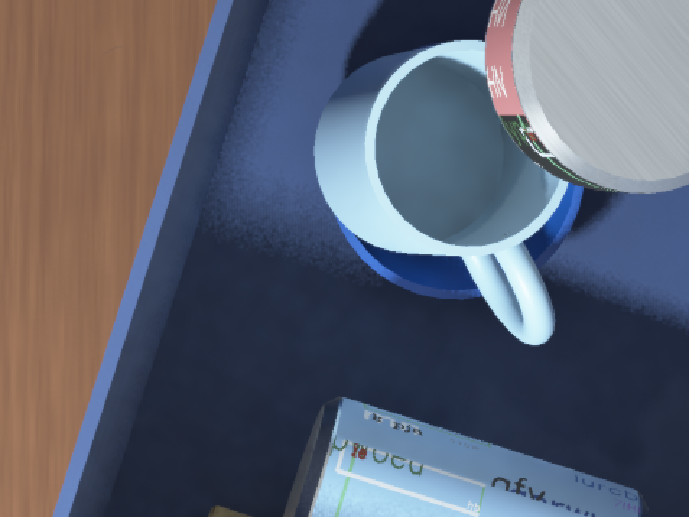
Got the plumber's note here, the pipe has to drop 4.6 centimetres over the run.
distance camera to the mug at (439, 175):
104 centimetres
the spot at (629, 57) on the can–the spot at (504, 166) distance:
11 centimetres
